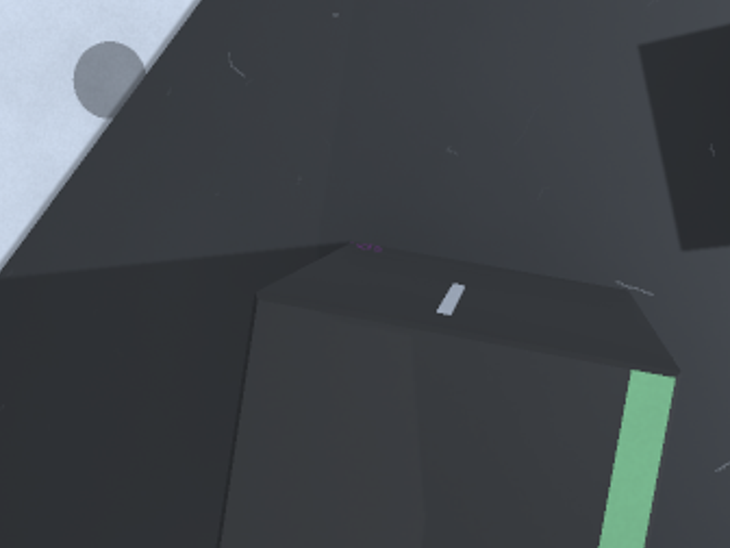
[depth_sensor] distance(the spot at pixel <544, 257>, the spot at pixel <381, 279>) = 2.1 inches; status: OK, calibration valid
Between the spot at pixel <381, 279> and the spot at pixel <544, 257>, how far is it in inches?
2.1 inches.
